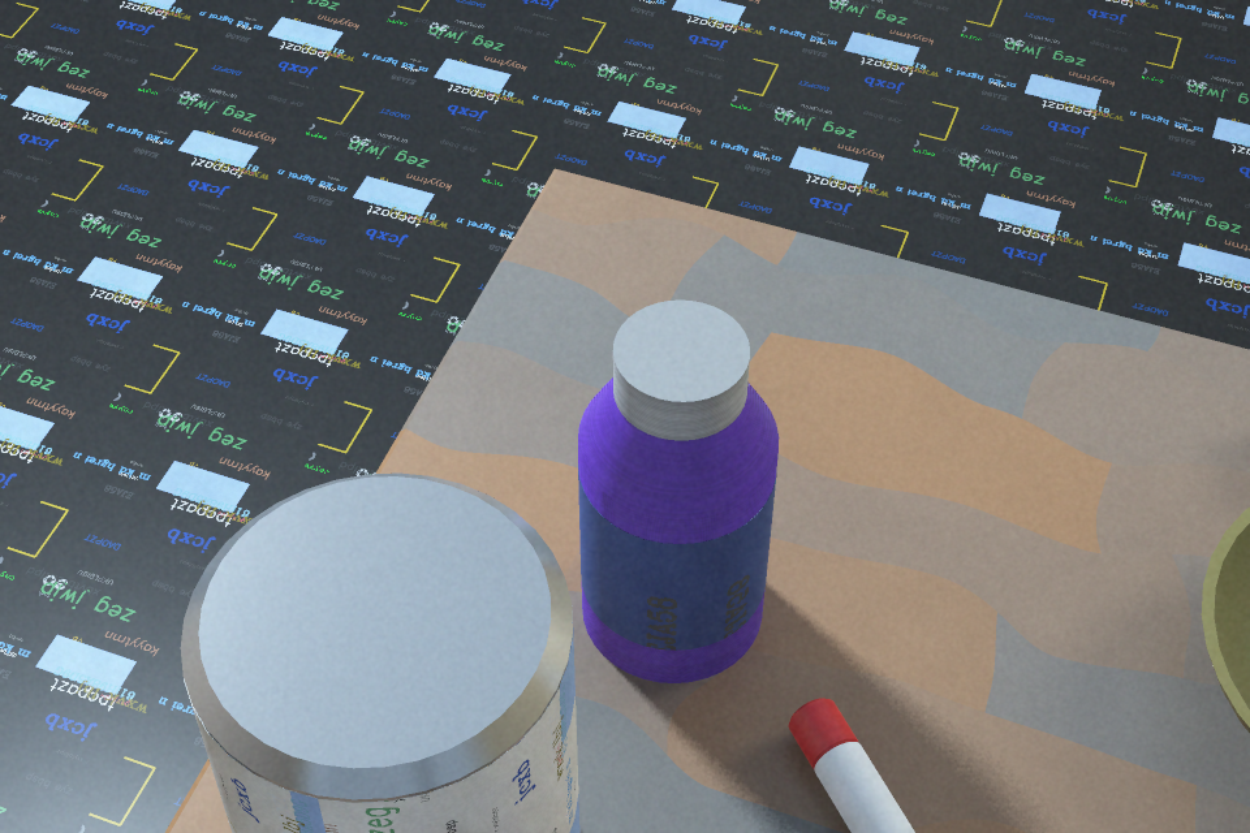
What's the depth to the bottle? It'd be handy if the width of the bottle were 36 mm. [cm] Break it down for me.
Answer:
Physical size ≈ 4.4 cm
Edge pixels: (580, 491), (774, 491)
Apparent size = 774 - 580 = 194 px
Focal length ≈ 1950 px
Depth = focal length * physical size / apparent size = 1950 * 4.4 / 194 = 44.2 cm
